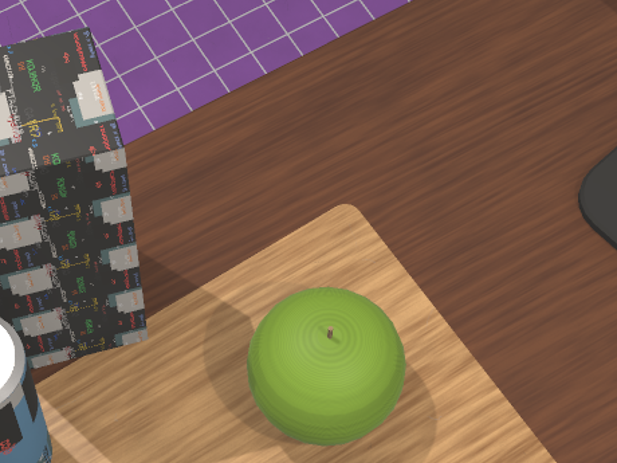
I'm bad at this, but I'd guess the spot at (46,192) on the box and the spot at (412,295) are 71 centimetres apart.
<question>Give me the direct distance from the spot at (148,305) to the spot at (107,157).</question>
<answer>20.8 centimetres</answer>
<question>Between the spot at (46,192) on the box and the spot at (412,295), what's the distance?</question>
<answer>26.6 centimetres</answer>
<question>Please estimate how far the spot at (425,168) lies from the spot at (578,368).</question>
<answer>15 centimetres</answer>
